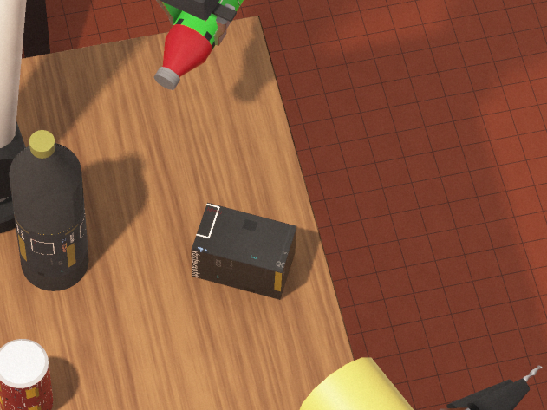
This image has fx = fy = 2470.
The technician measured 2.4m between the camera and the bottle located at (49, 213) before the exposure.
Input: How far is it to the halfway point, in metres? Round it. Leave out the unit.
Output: 1.2
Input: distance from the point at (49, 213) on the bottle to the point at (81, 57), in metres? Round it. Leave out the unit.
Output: 0.3
